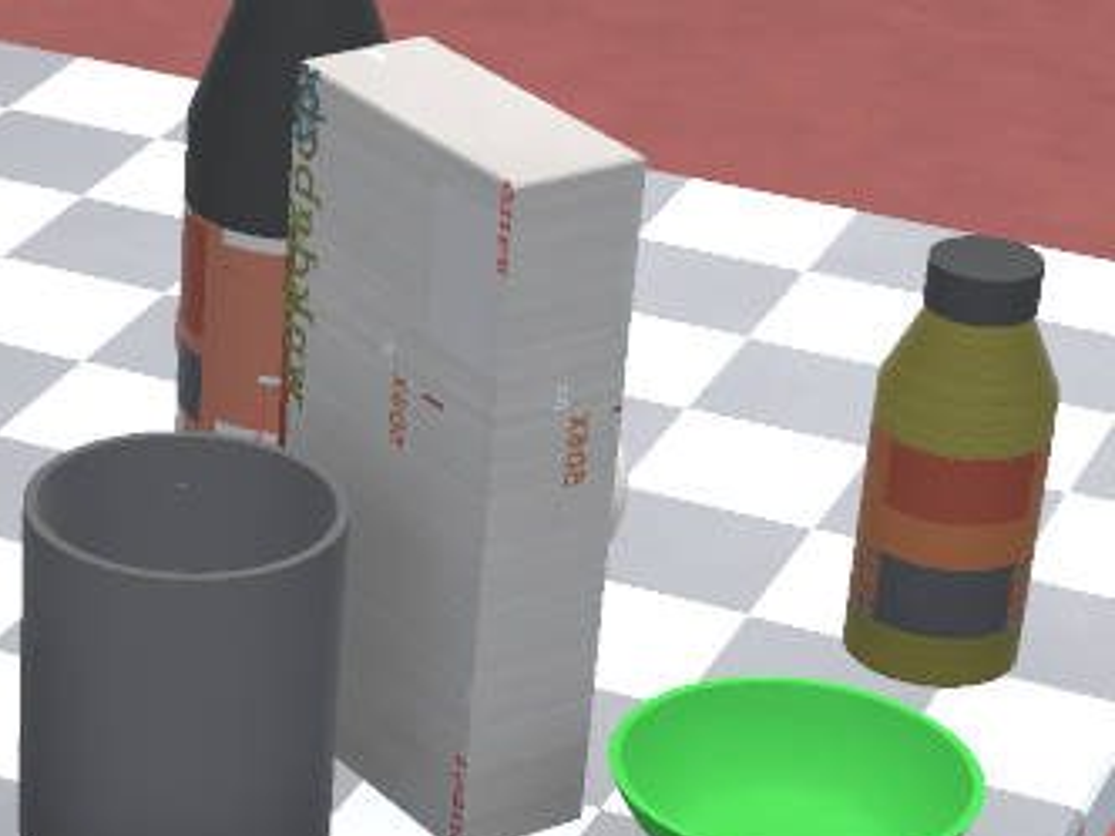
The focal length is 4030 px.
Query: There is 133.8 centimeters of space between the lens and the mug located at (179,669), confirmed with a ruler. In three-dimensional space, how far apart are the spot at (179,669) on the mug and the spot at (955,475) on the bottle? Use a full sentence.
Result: A straight line from the spot at (179,669) on the mug to the spot at (955,475) on the bottle would be 33.3 centimeters long.
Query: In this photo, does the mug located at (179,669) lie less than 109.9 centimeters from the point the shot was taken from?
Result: No.
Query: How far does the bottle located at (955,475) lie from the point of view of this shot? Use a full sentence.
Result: The bottle located at (955,475) is at a depth of 148.3 centimeters.
